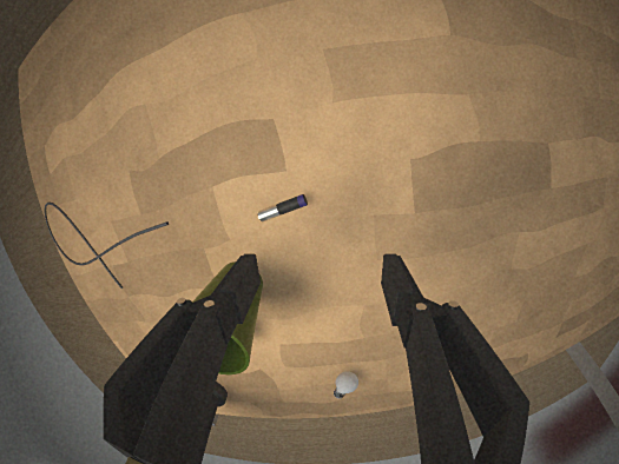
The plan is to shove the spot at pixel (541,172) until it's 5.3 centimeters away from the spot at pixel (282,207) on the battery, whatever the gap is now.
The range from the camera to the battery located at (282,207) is 21.7 centimeters.
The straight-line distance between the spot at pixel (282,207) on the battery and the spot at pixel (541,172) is 26.8 centimeters.
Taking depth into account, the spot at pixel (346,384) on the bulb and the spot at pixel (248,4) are 42.8 centimeters apart.
